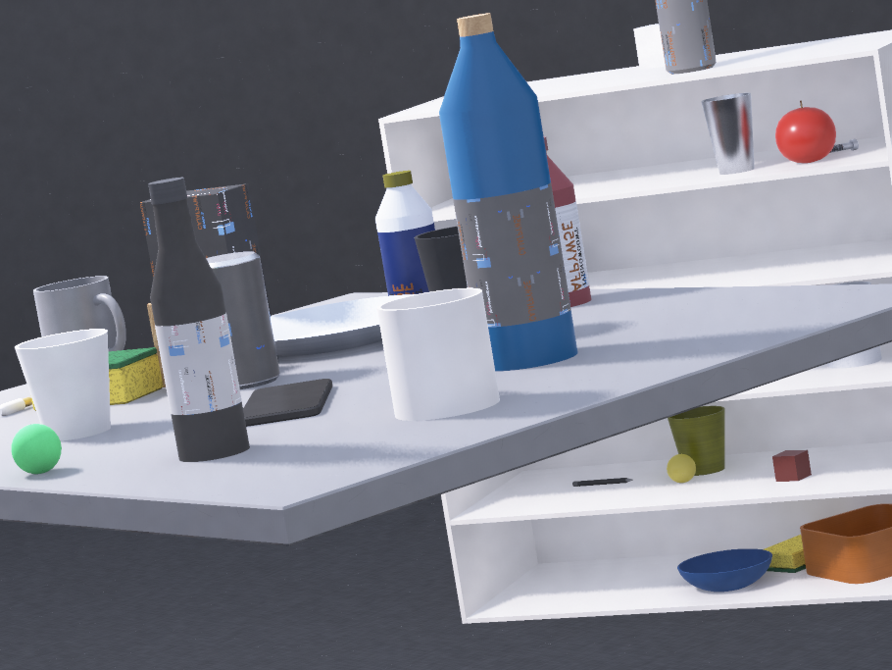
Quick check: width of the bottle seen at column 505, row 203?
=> 0.09 metres
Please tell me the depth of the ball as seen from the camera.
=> 2.57 metres
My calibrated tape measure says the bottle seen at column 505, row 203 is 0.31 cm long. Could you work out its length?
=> 0.31 cm can't be right. It looks like about 0.31 metres.
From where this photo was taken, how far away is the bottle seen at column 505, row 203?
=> 2.67 metres
